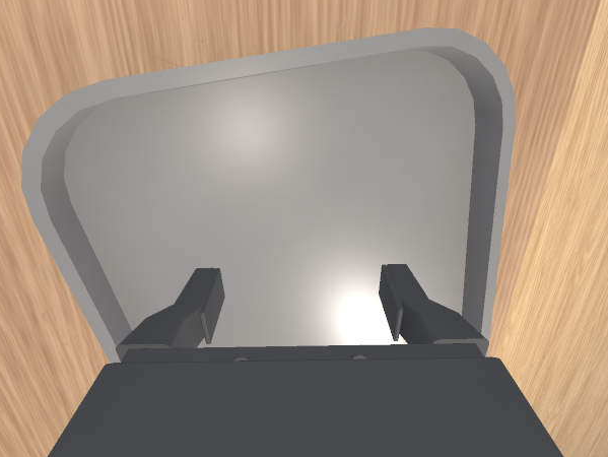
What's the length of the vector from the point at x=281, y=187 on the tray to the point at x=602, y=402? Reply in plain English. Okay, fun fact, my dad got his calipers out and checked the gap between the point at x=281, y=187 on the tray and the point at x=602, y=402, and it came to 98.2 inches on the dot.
It's 98.2 inches.
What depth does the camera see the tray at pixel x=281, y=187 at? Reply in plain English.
6.8 inches from the camera.
